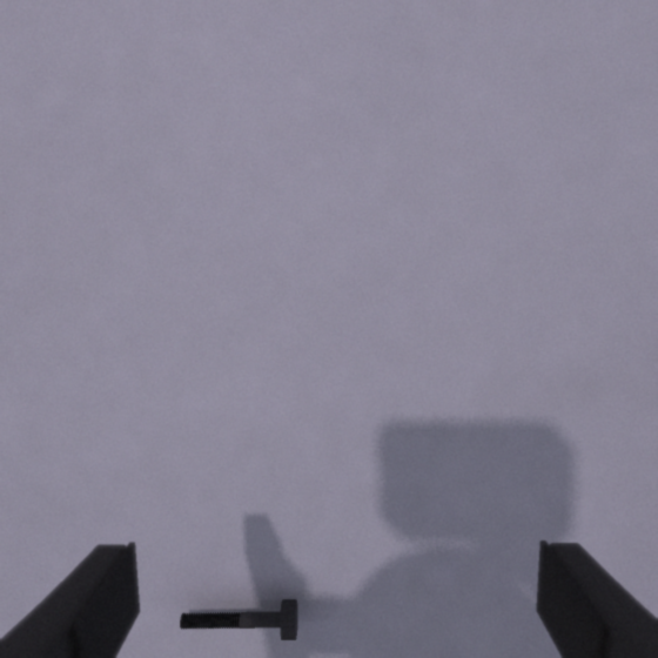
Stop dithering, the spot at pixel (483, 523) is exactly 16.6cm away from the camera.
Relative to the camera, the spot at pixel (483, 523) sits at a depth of 16.6cm.
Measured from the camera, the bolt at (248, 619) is 16.5cm away.
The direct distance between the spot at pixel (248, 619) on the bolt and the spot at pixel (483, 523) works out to 7.7cm.
